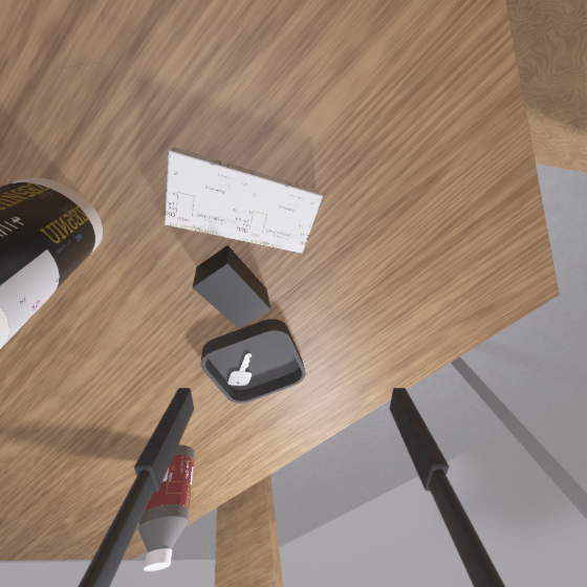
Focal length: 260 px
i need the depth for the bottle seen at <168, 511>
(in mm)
about 350 millimeters
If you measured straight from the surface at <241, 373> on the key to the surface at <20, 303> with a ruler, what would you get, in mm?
about 243 millimeters
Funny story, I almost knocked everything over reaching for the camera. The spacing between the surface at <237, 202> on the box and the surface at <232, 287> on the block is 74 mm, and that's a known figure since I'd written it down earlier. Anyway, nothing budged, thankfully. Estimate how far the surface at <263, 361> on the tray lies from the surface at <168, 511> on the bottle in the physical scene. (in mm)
about 250 millimeters
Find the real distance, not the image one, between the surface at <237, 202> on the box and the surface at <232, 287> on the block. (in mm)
74 millimeters
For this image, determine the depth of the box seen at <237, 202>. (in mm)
about 213 millimeters
